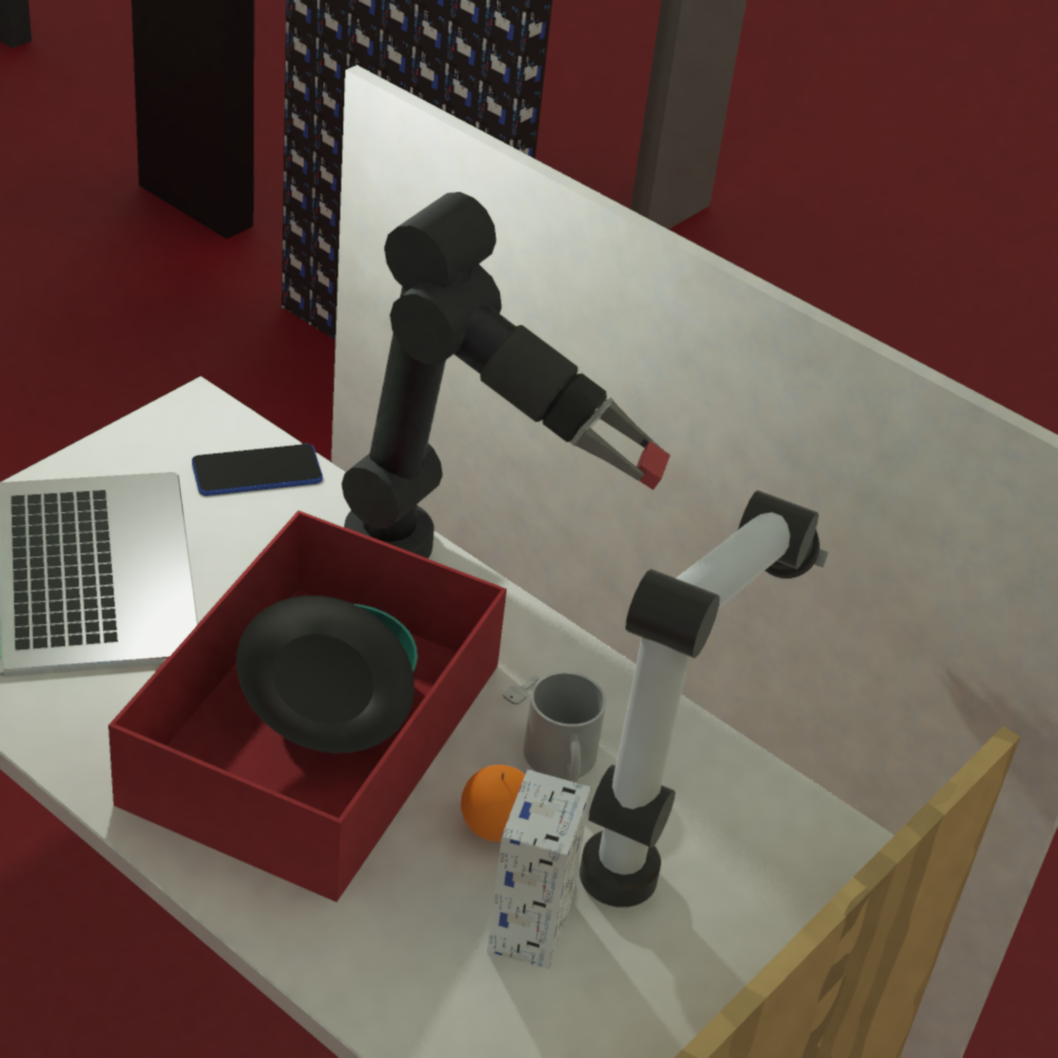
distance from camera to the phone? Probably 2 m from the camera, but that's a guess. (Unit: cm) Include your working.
Physical size ≈ 15.4 cm
Opposite edges: (195, 476), (319, 463)
Apparent size = √((319 − 195)² + (476 − 463)²) = 125 px
Focal length ≈ 1960 px
Depth = focal length × physical size / apparent size = 1960 × 15.4 / 125 = 241.5 cm
